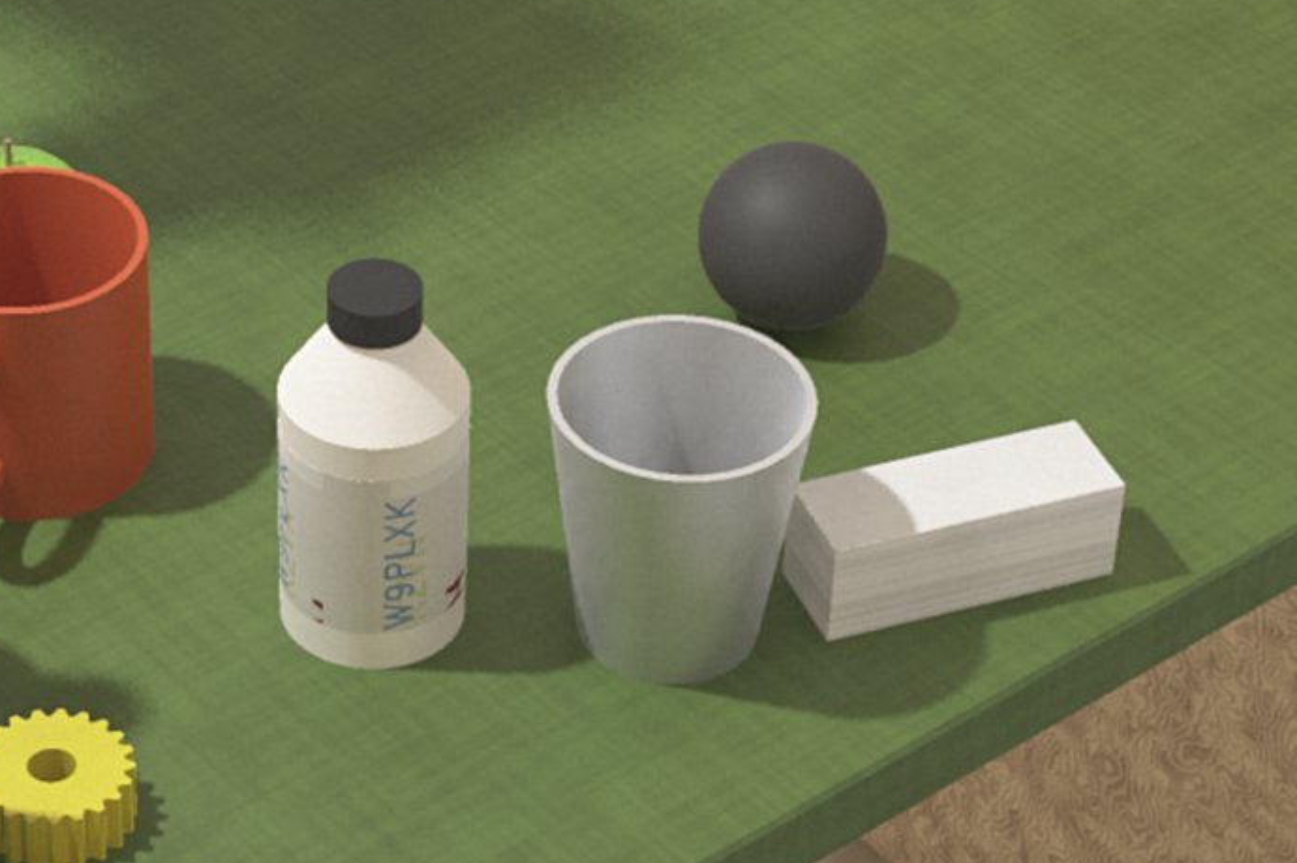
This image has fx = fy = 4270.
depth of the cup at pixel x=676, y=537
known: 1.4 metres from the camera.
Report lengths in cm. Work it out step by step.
Distance = 140.0 cm (given)
So the depth is 140.0 cm.
